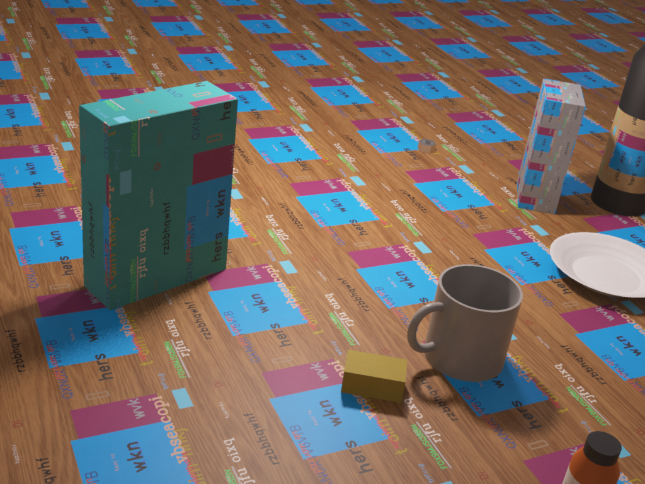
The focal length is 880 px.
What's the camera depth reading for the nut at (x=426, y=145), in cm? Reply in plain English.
146.6 cm from the camera.

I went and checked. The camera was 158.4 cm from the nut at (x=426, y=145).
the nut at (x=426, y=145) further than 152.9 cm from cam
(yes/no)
Yes

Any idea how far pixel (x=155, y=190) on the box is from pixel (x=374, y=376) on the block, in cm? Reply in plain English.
Straight line: 33.6 cm.

